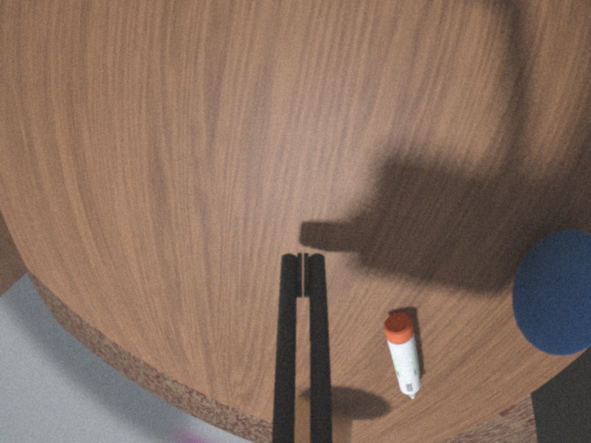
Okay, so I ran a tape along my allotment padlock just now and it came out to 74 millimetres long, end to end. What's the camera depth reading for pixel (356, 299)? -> About 151 millimetres
